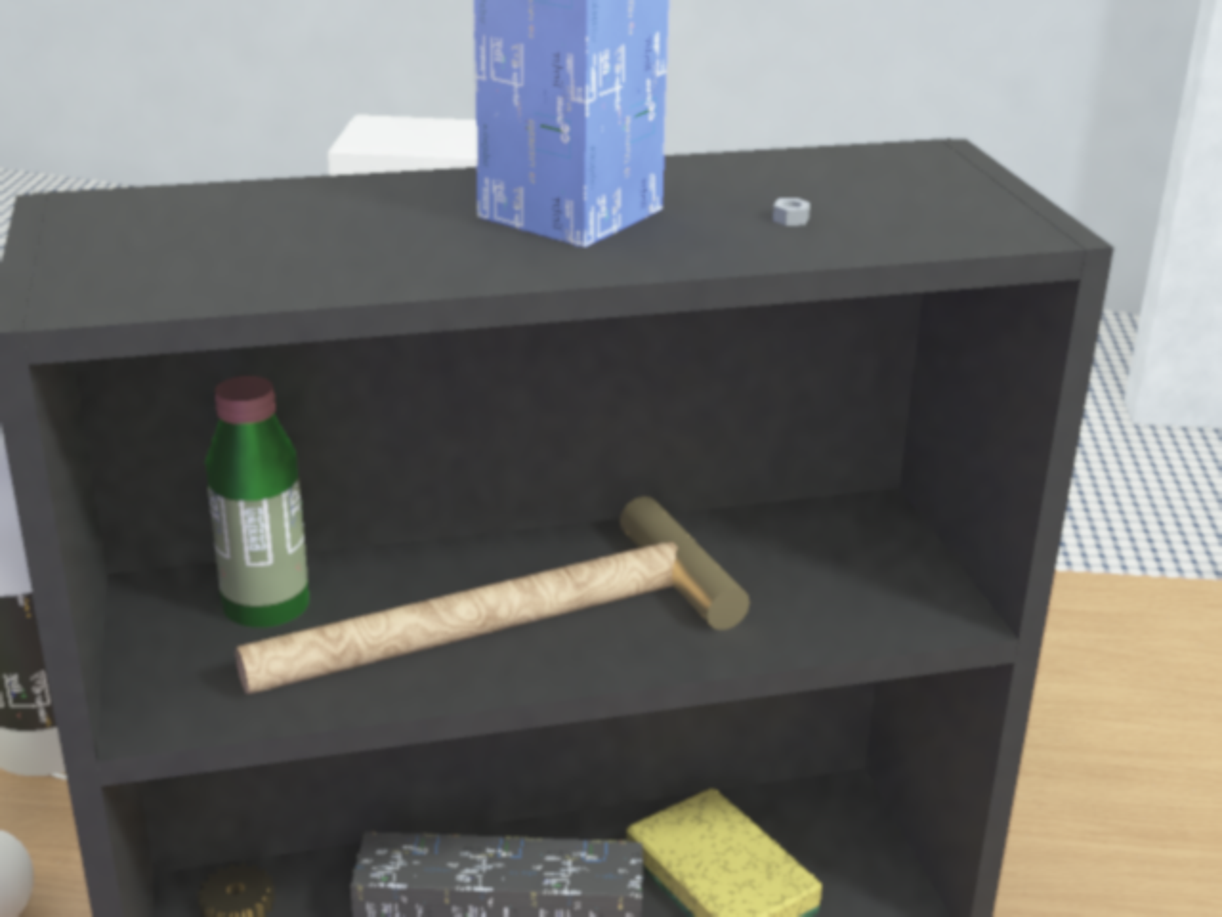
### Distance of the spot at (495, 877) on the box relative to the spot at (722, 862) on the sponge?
14.9 cm

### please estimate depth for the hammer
89.2 cm

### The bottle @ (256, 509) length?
14.2 cm

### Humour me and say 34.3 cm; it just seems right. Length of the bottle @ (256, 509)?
14.2 cm

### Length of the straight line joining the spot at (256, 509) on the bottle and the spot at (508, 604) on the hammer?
14.6 cm

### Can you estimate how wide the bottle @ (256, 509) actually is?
4.6 cm

